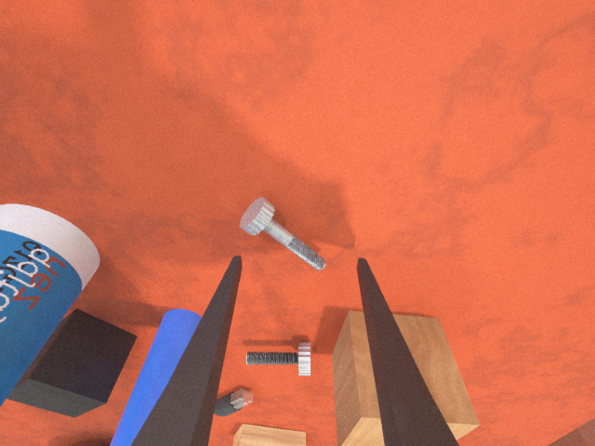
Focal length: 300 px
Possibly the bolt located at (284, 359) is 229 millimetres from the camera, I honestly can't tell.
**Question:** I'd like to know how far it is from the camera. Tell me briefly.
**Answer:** 180 millimetres or so.

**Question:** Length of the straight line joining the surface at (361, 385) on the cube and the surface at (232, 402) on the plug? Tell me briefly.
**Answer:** My estimate is 142 millimetres.

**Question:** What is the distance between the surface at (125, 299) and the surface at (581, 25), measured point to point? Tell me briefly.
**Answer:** Just about 213 millimetres.

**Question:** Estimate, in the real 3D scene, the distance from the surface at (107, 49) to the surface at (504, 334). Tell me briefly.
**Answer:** About 232 millimetres, straight-line.

